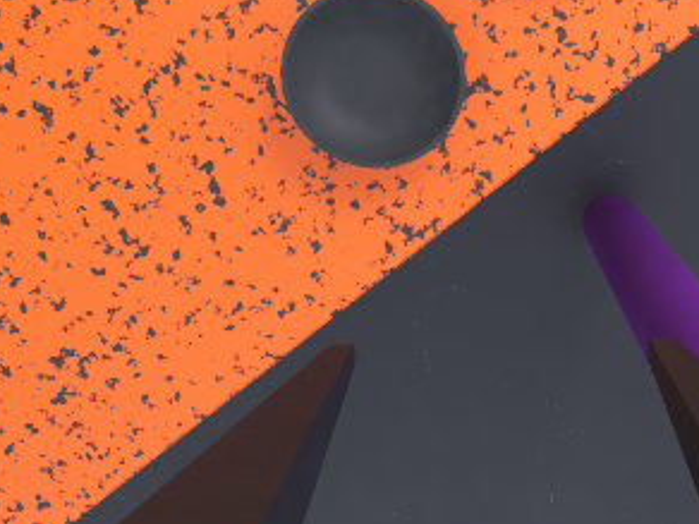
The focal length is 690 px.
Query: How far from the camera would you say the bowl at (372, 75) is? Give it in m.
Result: 0.35 metres.
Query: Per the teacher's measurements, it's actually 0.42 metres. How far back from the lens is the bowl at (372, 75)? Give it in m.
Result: 0.42 metres.
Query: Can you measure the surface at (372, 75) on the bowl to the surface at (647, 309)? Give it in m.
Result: 0.52 metres.
